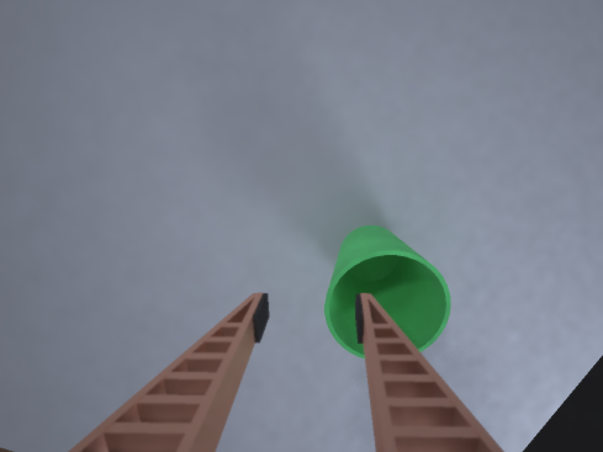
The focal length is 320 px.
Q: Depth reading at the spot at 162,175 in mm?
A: 288 mm.
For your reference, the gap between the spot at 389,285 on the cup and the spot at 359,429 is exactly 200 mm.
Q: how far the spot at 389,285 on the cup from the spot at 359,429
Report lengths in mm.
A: 200 mm.
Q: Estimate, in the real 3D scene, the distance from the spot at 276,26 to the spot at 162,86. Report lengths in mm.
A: 110 mm.
